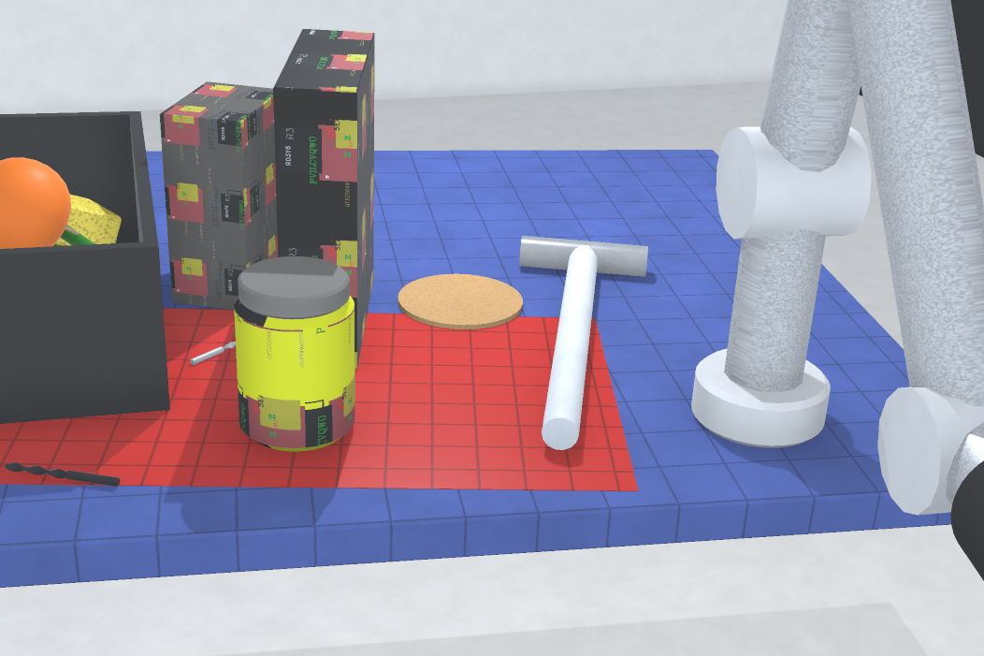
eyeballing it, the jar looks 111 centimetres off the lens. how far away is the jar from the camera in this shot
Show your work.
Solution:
Physical size ≈ 7.4 cm
Endpoints: (237, 353), (354, 353)
Apparent size = 354 - 237 = 117 px
Focal length ≈ 1390 px
Depth = focal length × physical size / apparent size = 1390 × 7.4 / 117 = 87.9 cm
